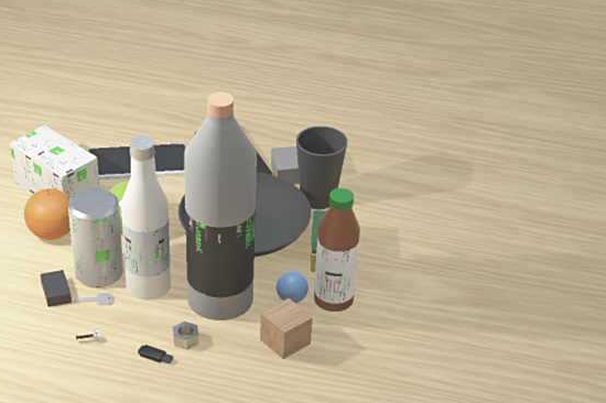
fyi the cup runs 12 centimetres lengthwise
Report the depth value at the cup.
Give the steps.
Physical size ≈ 12.0 cm (from the question)
Edges: (322, 126), (322, 208)
Apparent size = 208 - 126 = 82 px
Focal length ≈ 1360 px
Depth = focal length · physical size / apparent size = 1360 · 12.0 / 82 = 199.0 cm
